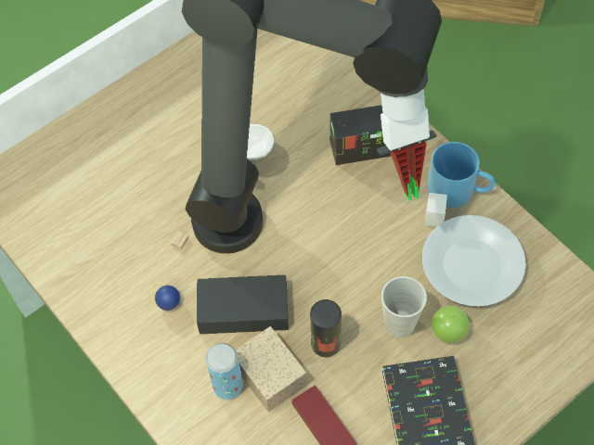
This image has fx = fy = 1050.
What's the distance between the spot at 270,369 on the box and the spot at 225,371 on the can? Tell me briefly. It comes to 0.1m.
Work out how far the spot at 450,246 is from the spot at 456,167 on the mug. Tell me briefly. Roughly 0.17m in a straight line.
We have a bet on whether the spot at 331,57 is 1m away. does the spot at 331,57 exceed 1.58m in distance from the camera yes
